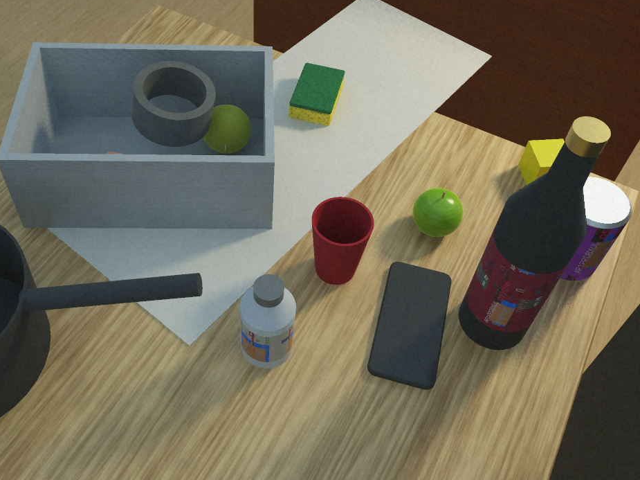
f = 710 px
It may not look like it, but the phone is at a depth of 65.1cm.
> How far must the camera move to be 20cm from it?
45.1cm
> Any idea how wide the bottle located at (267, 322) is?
4.4cm
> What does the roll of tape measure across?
7.8cm
